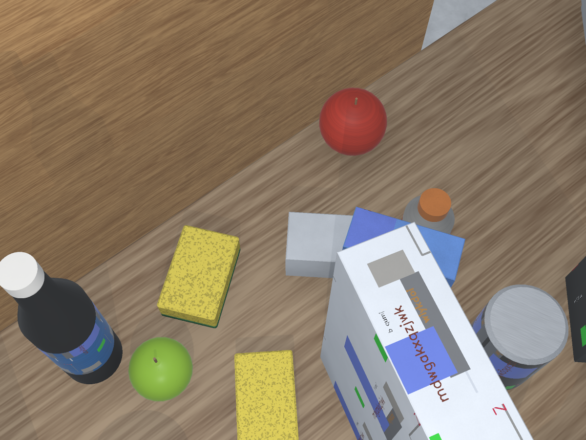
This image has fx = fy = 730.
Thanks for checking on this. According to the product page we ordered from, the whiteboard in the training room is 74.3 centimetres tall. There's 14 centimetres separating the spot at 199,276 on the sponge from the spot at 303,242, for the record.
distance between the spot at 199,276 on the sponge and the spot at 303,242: 14 centimetres.
